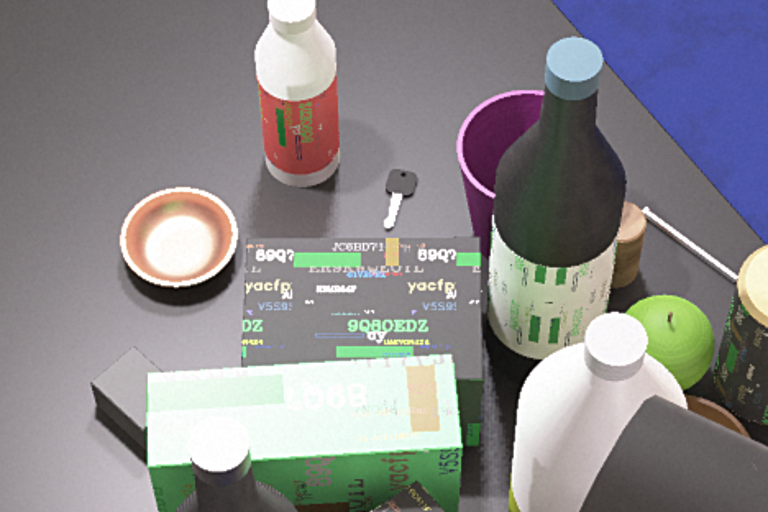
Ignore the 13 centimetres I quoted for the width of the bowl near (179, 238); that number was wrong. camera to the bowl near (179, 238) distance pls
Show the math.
True size ≈ 7.8 cm
Edges: (122, 237), (235, 237)
Apparent size = 235 − 122 = 113 px
Focal length ≈ 2070 px
Depth = focal length × true size ÷ apparent size = 2070 × 7.8 ÷ 113 = 142.9 cm
